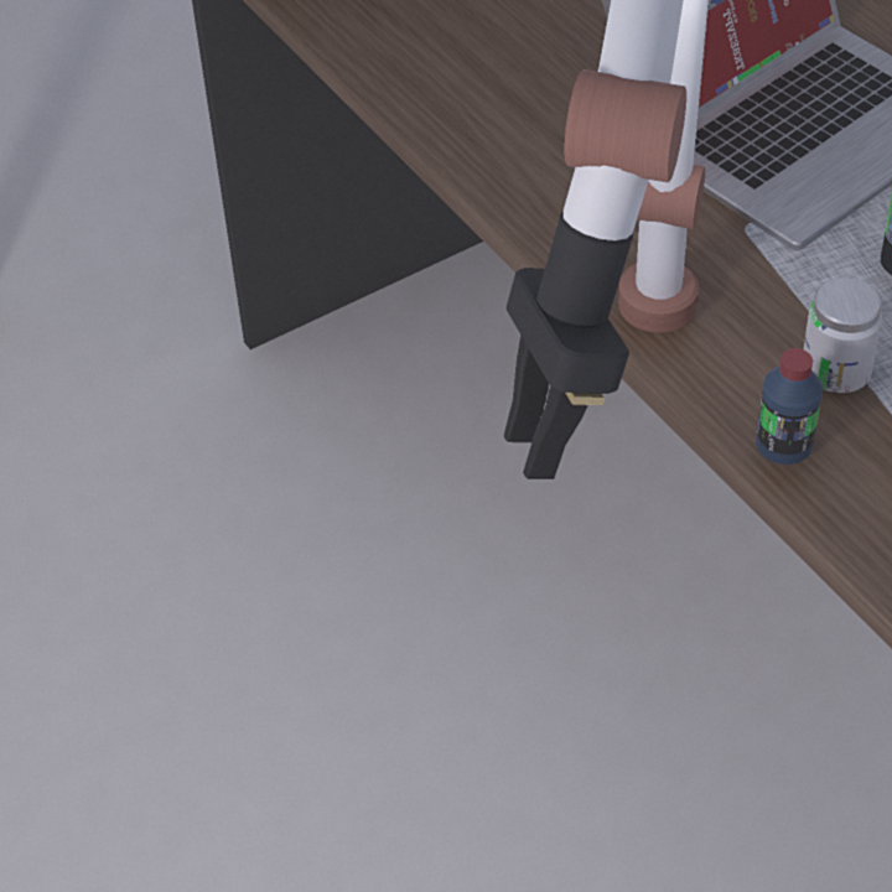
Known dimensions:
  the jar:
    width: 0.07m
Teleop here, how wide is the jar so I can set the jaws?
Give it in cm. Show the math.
True span ~ 7.0 cm, as given
No estimate is needed, so the answer is 7.0 cm.
